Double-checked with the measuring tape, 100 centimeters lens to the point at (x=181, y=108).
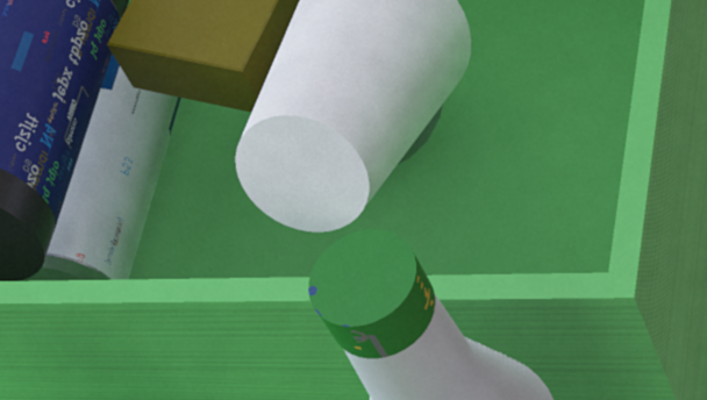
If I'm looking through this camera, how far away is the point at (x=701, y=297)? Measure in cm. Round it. 79
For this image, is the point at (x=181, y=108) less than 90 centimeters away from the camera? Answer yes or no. no
